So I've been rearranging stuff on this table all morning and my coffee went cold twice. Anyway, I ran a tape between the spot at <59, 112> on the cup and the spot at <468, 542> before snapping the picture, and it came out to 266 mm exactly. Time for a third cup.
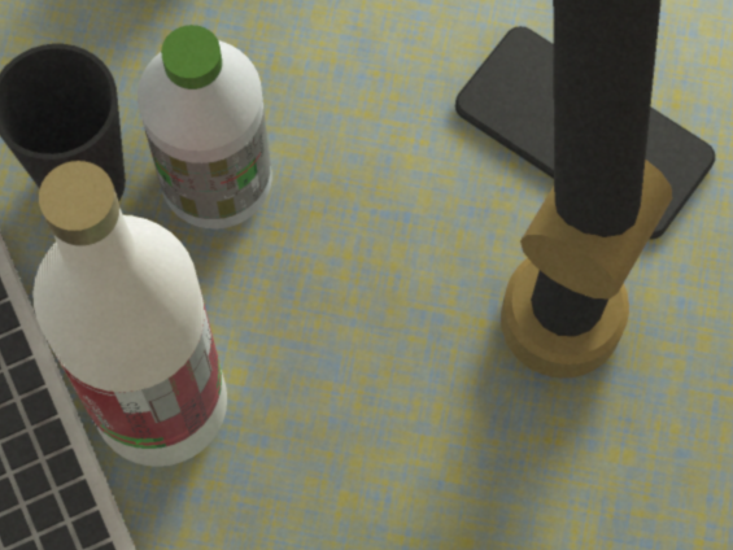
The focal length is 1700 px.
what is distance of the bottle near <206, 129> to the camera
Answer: ~700 mm
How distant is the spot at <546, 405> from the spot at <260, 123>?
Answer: ~180 mm
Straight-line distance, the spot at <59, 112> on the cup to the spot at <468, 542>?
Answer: 266 mm
